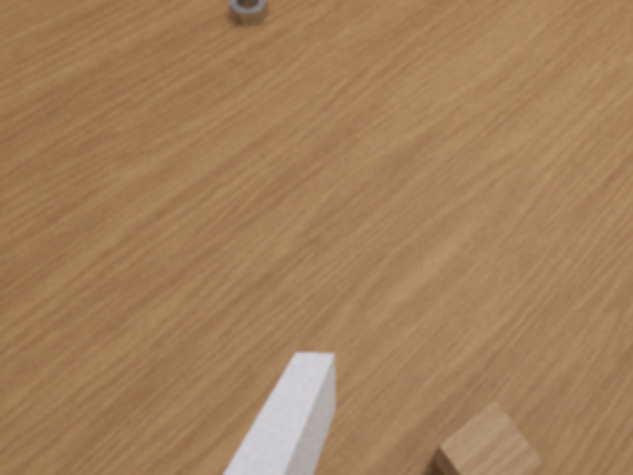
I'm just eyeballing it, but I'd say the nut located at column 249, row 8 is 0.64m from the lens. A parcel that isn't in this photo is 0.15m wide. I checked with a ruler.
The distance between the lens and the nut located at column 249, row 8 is 0.351m.
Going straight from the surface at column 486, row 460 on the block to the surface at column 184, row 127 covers 0.217m.
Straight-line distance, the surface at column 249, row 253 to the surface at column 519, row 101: 0.17m.
